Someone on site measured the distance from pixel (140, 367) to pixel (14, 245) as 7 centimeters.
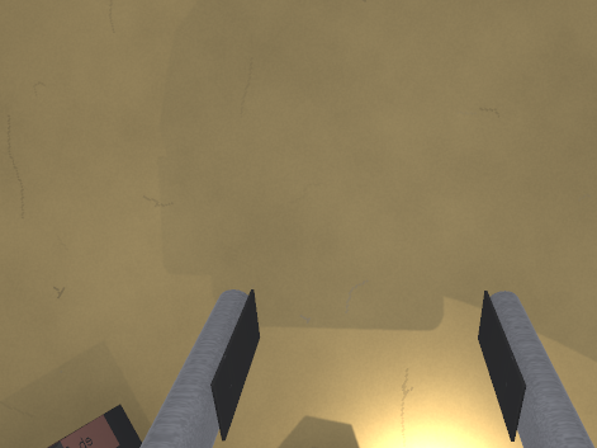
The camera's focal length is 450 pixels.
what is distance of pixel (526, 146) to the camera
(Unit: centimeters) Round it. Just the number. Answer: 16
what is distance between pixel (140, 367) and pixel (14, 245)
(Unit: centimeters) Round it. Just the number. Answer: 7
